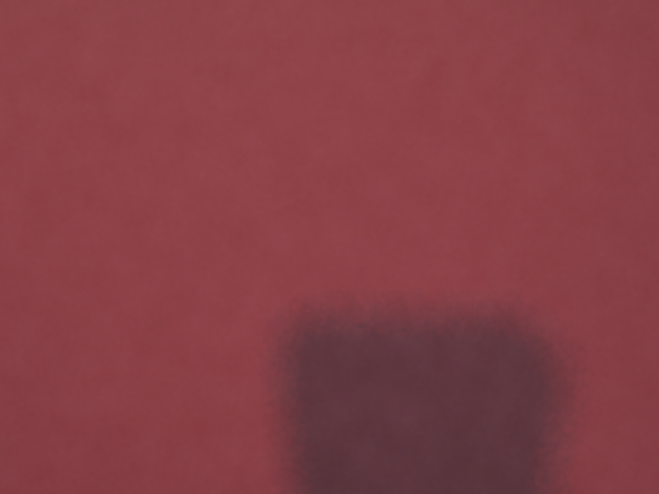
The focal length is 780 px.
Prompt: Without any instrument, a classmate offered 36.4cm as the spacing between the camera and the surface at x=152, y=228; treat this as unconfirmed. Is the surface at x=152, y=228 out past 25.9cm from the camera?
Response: No

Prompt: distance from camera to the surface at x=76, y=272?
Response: Approximately 9.8cm

